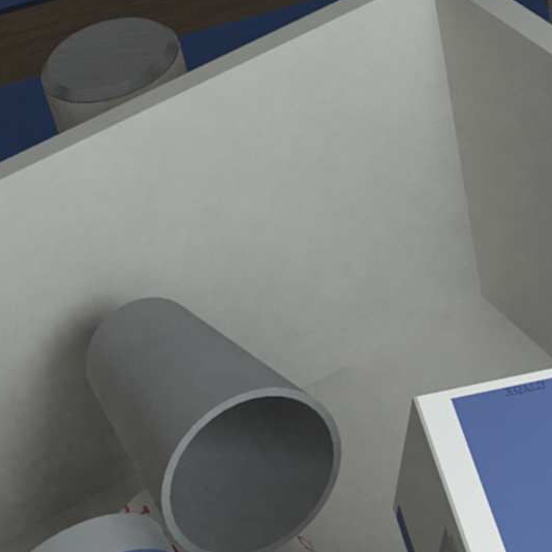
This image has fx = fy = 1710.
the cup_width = 61 millimetres
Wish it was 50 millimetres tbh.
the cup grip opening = 61 millimetres
